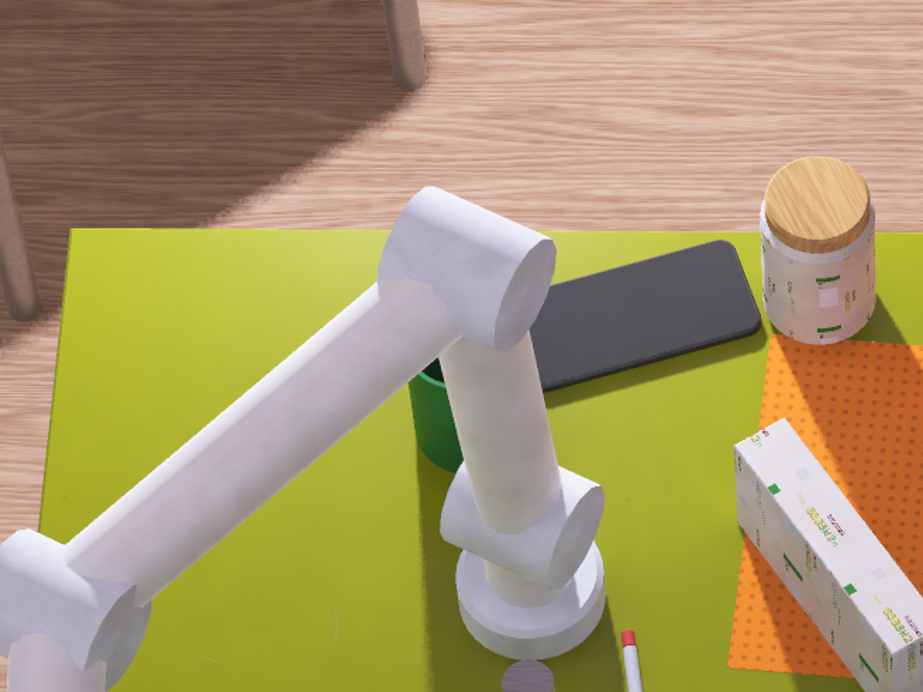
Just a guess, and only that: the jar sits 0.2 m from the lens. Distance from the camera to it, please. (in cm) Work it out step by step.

Physical size ≈ 7.1 cm
Endpoints: (761, 250), (874, 250)
Size in pixels = 874 - 761 = 113 px
Focal length ≈ 5460 px
Depth = focal length * physical size / size in pixels = 5460 * 7.1 / 113 = 343.1 cm
